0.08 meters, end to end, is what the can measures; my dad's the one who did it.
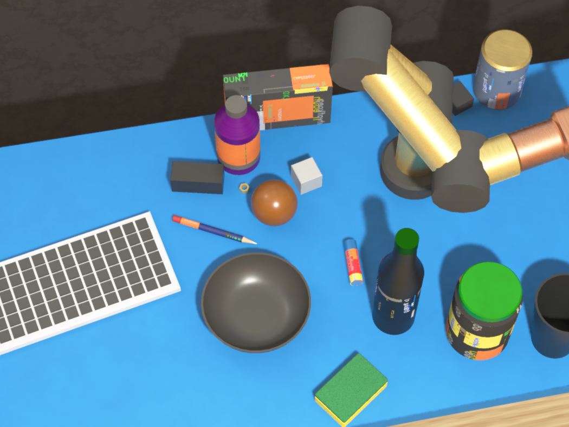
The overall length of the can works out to 0.08 meters.
